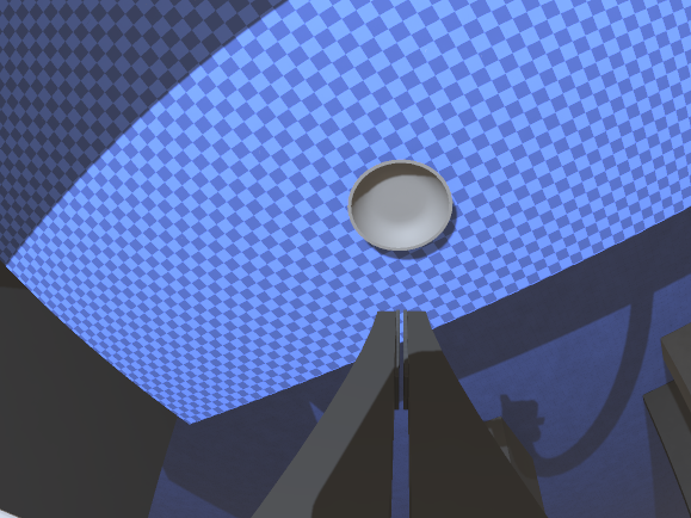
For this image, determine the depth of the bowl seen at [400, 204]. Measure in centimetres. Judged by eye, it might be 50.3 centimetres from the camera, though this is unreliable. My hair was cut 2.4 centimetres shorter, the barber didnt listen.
Approx. 38.9 centimetres

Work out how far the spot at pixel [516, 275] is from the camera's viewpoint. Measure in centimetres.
Approx. 43.2 centimetres

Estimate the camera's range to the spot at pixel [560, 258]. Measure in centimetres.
Approx. 41.6 centimetres

